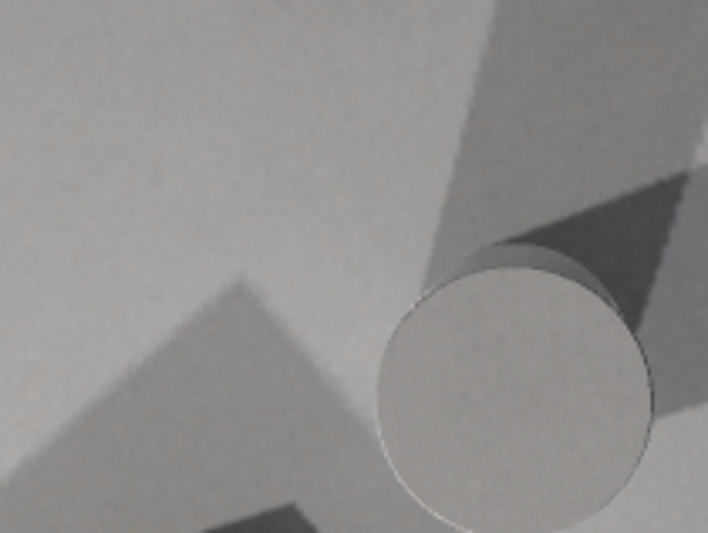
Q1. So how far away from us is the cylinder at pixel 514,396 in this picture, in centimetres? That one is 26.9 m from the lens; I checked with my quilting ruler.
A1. 26.9 m can't be right. It looks like about 26.9 cm.

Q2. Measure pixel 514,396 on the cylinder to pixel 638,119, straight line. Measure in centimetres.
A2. approx. 10.4 cm

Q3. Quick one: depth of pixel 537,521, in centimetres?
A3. approx. 27 cm

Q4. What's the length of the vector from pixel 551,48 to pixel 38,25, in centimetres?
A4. approx. 13.1 cm

